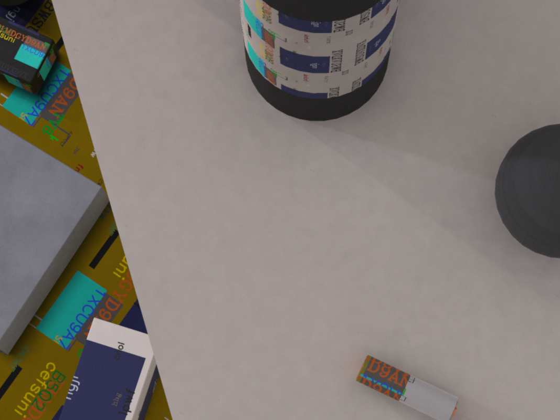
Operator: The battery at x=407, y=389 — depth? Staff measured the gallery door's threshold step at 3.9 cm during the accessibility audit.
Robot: Depth: 71.7 cm.
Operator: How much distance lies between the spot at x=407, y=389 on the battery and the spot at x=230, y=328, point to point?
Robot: Just about 9.5 cm.
